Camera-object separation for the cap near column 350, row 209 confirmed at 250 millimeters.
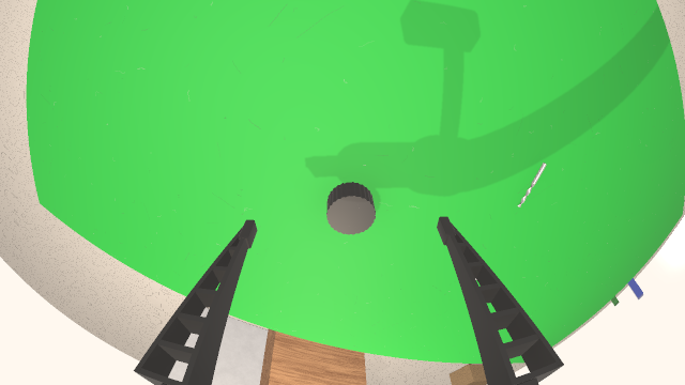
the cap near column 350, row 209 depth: 250 millimeters
